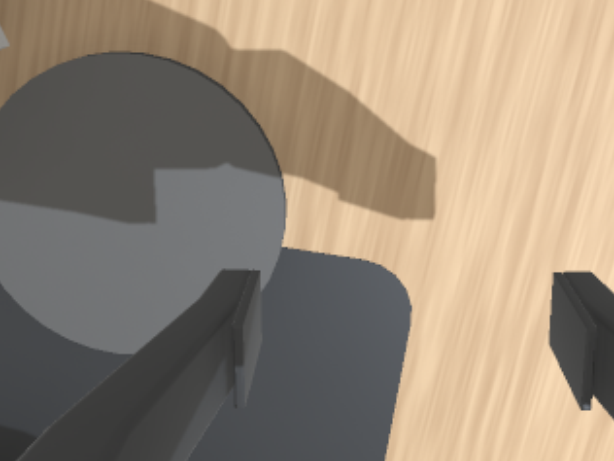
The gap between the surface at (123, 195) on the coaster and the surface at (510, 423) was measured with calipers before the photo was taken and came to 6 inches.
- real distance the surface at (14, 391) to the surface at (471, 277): 6 inches
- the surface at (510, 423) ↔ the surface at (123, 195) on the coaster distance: 6 inches
